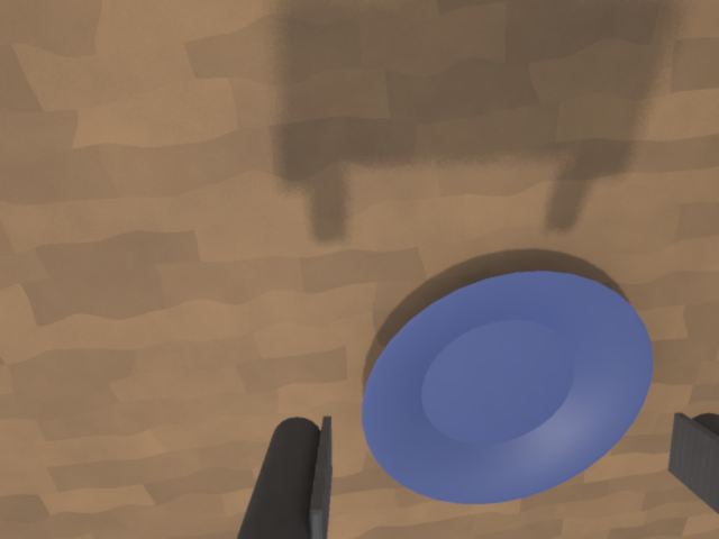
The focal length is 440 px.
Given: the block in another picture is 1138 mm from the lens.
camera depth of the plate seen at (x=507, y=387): 225 mm
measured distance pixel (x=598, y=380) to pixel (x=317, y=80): 193 mm
